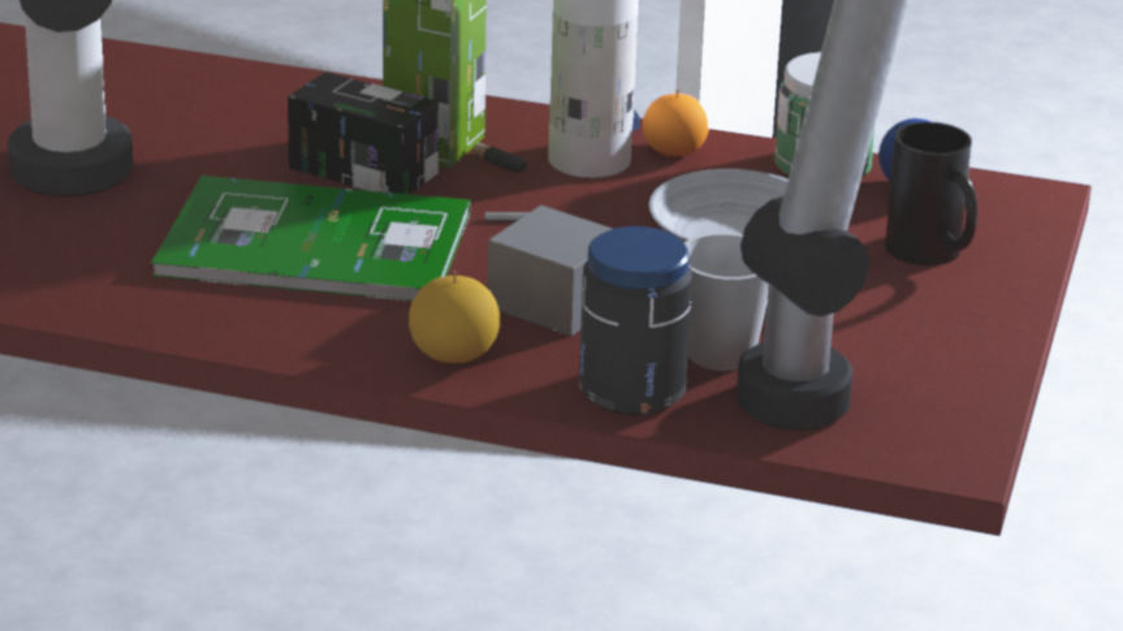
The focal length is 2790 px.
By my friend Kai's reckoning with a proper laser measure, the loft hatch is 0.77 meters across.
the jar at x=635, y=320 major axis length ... 0.15 meters.
